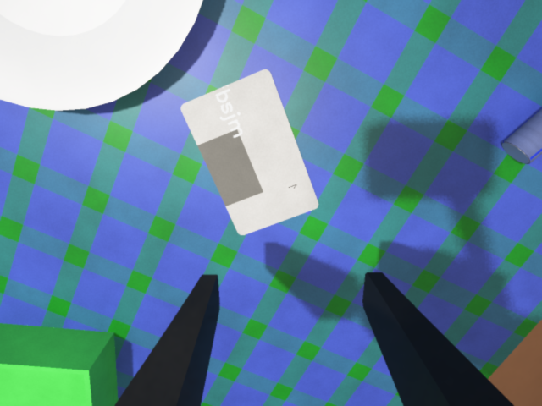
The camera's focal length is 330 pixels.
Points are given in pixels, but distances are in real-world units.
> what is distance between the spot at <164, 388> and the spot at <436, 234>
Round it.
0.18 m.
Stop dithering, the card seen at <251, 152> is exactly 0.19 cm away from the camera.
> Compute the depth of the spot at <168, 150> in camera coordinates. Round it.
0.19 m.
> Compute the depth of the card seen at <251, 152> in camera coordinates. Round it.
About 0.19 m, going by the photo. Is 0.19 cm a typo?
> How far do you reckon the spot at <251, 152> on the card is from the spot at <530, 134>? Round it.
0.15 m.
